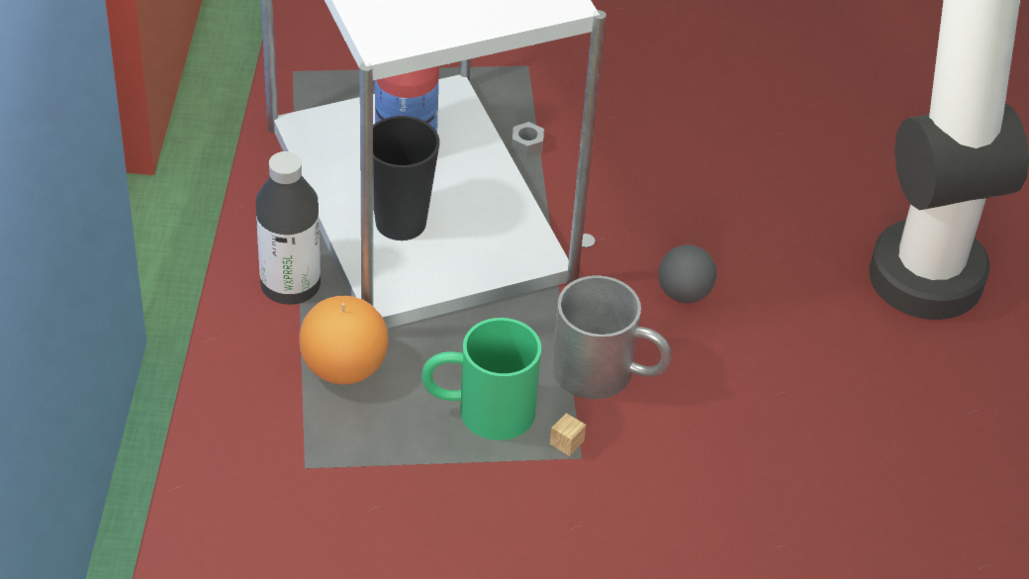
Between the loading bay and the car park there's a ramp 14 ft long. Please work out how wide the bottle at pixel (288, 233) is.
The bottle at pixel (288, 233) has a width of 0.2 ft.
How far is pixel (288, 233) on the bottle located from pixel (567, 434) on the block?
The direct distance between pixel (288, 233) on the bottle and pixel (567, 434) on the block works out to 1.1 ft.
